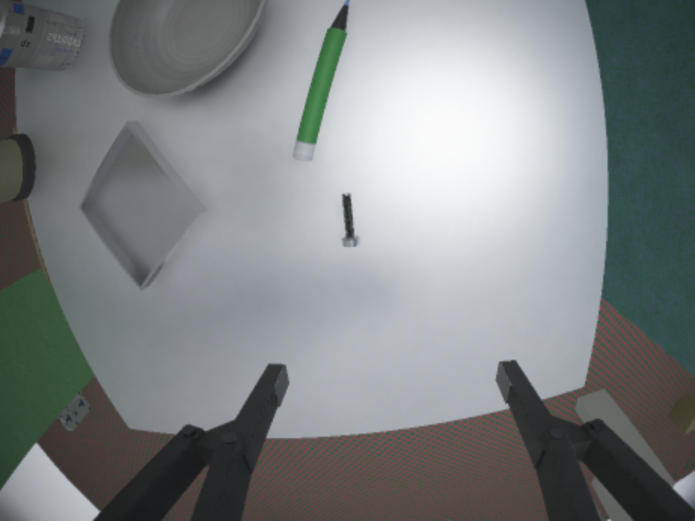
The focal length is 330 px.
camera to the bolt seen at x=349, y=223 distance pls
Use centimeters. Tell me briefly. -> Roughly 26.7 cm.
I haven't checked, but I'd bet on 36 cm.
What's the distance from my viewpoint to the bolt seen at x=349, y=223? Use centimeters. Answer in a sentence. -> The bolt seen at x=349, y=223 sits about 26.7 cm away.
